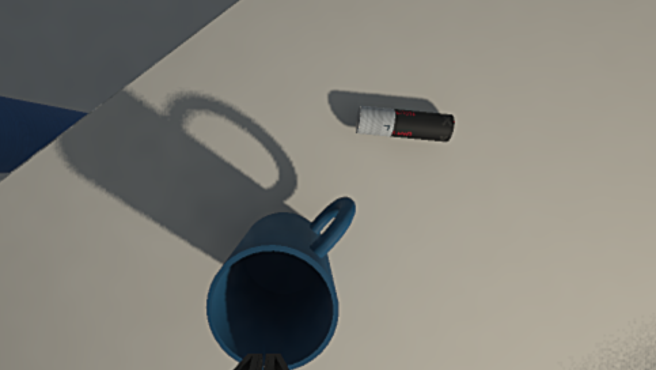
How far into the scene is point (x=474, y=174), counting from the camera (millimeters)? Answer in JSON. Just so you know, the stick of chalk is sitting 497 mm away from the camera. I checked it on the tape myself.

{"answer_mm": 311}

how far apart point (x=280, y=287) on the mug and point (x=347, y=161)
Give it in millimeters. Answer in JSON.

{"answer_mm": 119}

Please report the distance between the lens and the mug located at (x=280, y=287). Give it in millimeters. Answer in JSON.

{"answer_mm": 304}

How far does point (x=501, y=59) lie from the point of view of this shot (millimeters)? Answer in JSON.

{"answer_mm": 305}

